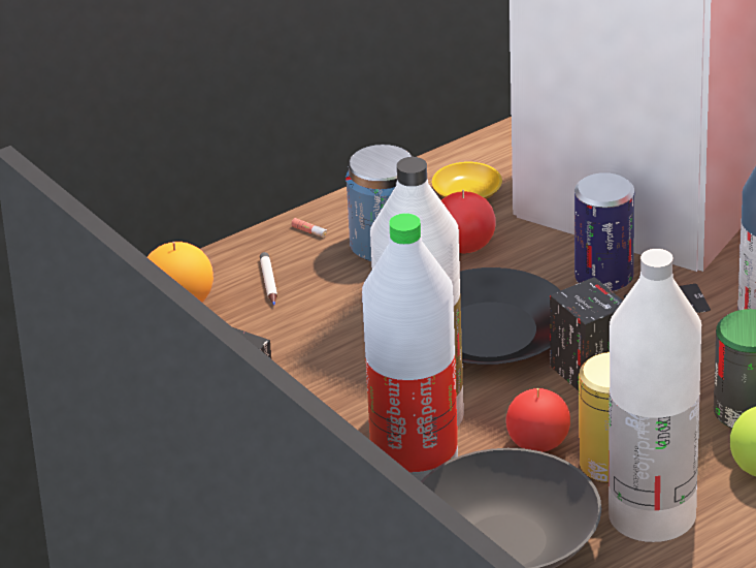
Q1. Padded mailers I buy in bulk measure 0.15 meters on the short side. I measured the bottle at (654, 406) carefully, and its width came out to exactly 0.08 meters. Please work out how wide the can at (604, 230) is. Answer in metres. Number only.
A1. 0.06

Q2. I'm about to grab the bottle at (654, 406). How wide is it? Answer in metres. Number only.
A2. 0.08

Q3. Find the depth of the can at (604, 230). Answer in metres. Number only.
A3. 2.9

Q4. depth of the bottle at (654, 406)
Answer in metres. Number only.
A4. 2.53

